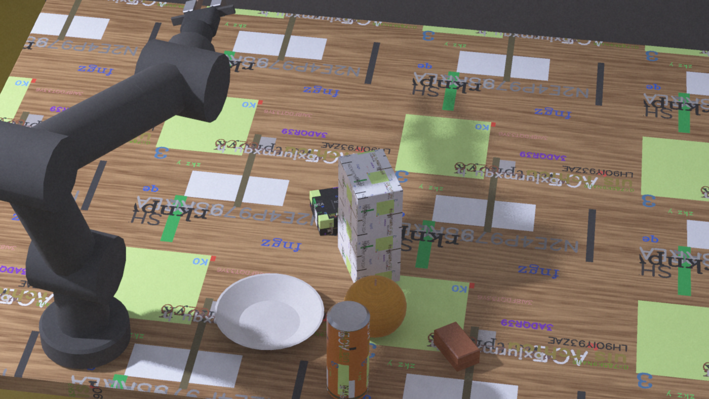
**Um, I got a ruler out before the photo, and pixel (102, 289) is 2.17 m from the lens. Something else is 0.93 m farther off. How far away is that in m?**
3.1 m

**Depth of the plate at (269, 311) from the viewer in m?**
2.32 m

